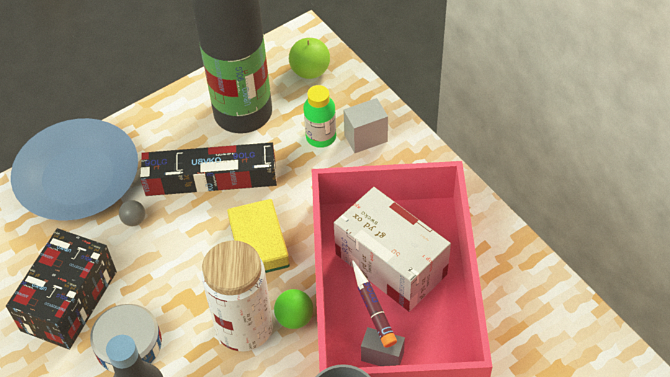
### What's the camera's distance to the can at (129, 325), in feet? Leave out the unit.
4.2

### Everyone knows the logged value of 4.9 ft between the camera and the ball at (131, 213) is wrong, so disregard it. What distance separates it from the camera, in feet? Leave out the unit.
4.6

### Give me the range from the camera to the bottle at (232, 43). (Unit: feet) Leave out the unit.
4.5

